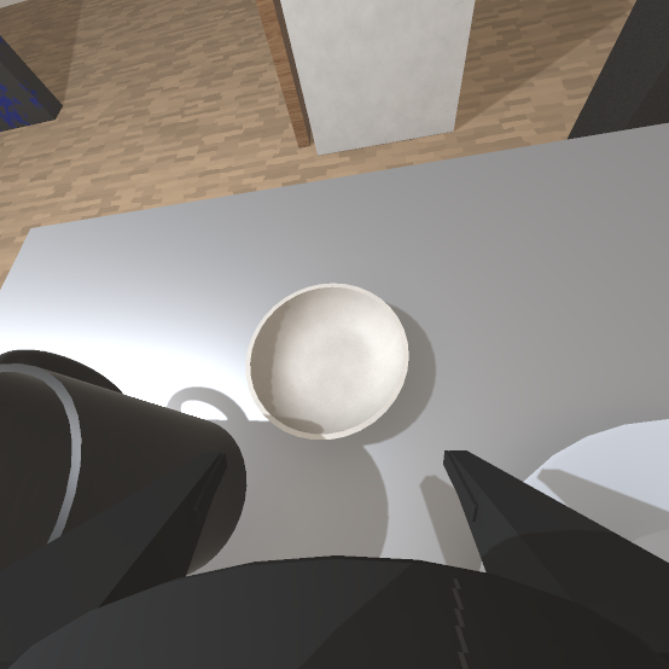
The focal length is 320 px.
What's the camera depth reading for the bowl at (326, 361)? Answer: Roughly 20.9 cm.
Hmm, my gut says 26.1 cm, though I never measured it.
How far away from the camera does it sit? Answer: About 20.9 cm.
